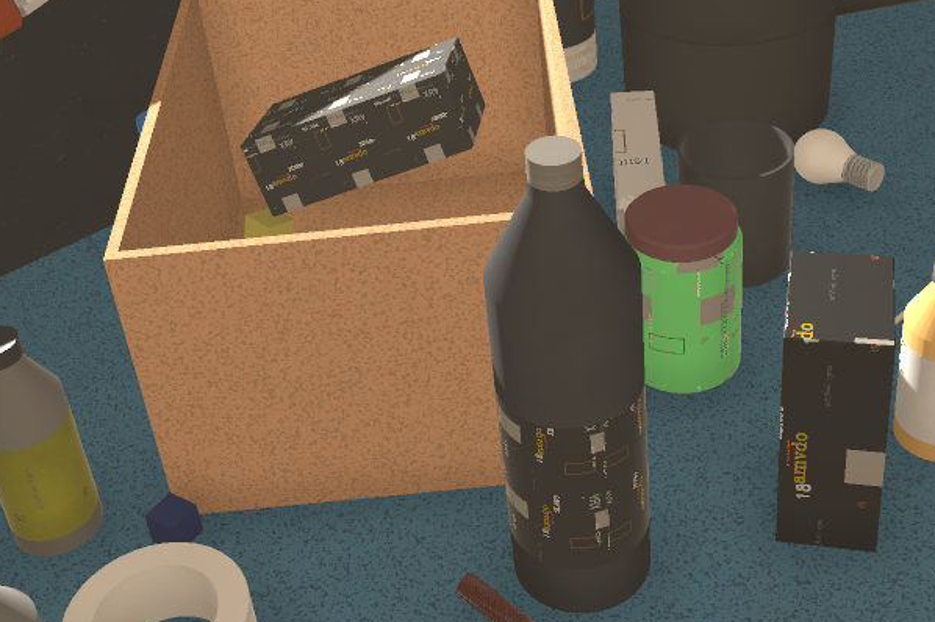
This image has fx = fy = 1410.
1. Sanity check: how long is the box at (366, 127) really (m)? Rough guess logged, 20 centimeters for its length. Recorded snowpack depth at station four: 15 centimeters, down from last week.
around 0.179 m
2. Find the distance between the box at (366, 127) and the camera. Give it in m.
around 1.023 m
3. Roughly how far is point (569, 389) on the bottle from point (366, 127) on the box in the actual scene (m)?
around 0.321 m
